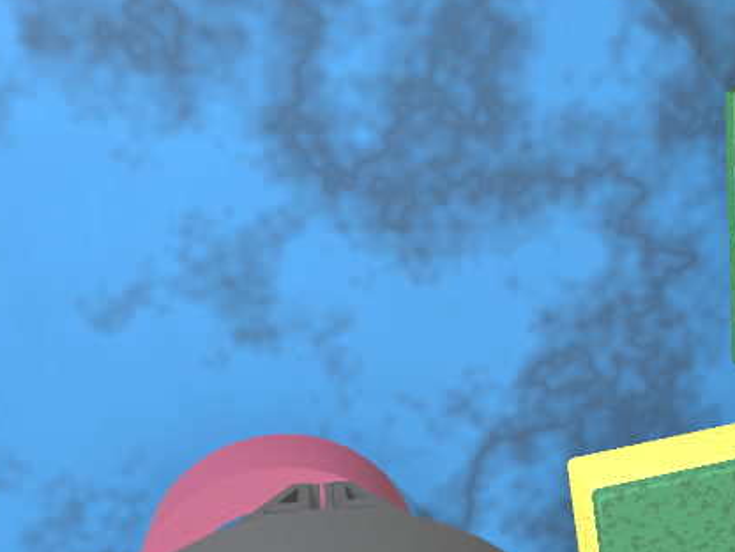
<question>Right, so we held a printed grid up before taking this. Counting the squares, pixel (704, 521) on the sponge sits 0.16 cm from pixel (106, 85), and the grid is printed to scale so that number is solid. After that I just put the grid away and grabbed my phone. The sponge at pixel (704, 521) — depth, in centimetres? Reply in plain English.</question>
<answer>It's 24.6 cm away.</answer>
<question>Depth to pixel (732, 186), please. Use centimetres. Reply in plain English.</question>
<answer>The depth is 24.3 cm.</answer>
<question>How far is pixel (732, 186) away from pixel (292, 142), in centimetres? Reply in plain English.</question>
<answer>approx 15.9 cm</answer>
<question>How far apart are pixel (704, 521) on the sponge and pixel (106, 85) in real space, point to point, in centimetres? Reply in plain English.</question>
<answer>That 0.16 cm doesn't fit this picture. I'd estimate 25.8 cm.</answer>
